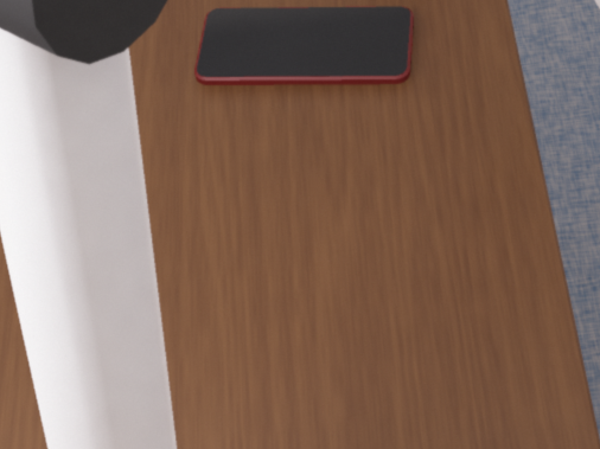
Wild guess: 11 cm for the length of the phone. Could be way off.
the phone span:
15.3 cm
